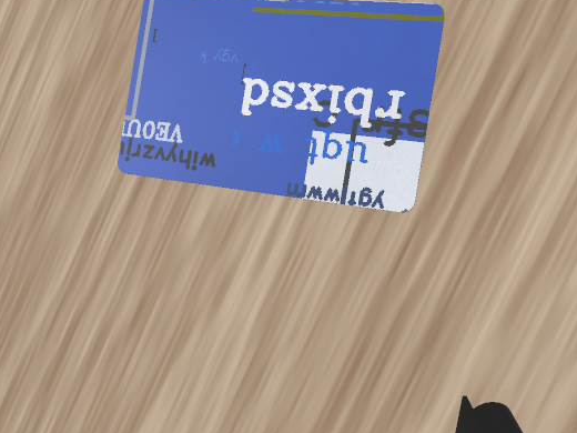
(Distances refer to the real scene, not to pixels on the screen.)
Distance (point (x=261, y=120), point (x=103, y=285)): 7 cm
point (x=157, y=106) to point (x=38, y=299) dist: 7 cm
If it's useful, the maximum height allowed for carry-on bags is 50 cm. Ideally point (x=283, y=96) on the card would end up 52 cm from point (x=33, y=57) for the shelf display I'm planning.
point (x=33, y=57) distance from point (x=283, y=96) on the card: 8 cm
